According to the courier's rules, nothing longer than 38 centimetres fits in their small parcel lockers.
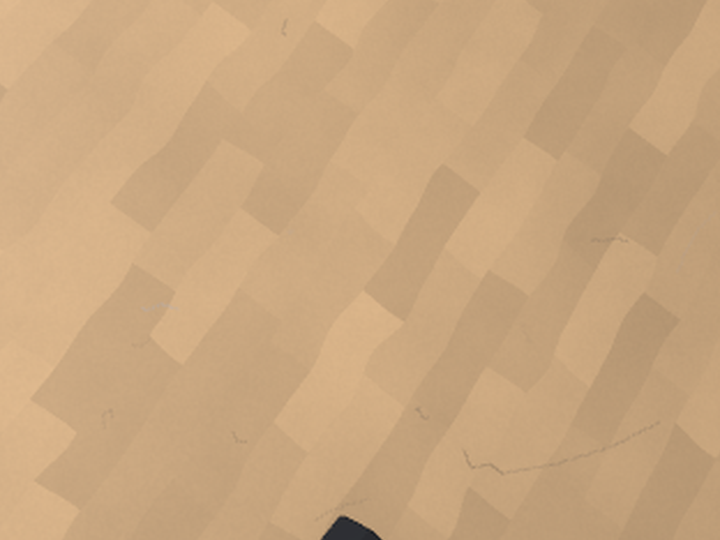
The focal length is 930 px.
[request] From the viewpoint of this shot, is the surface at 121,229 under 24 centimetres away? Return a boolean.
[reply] true
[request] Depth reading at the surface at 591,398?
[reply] 20 centimetres or so.
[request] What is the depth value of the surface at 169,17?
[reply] It's 19 centimetres away.
